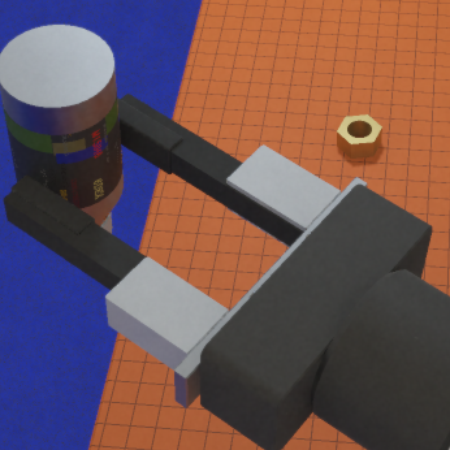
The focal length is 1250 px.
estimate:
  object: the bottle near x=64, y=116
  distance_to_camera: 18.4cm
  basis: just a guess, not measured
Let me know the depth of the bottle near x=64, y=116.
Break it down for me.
Physical size ≈ 6.8 cm
Edges: (52, 25), (67, 200)
Size in the image = √((67 − 52)² + (200 − 25)²) = 176 px
Depth = focal length × physical size / size in the image = 1250 × 6.8 / 176 = 48.3 cm
